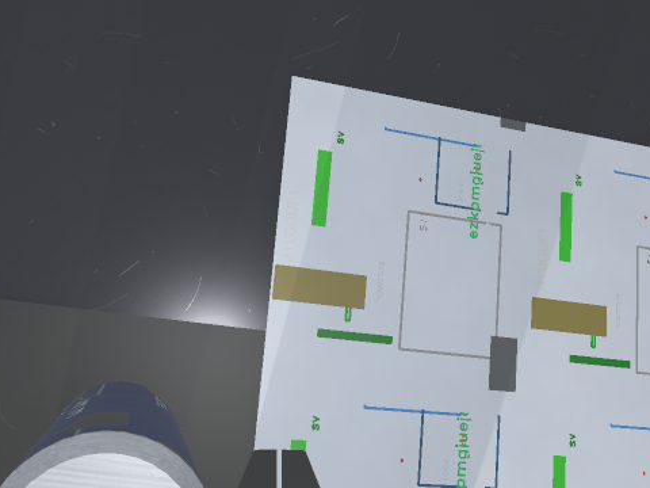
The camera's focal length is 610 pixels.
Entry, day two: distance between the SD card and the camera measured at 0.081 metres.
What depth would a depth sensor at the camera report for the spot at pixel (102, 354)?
around 0.26 metres
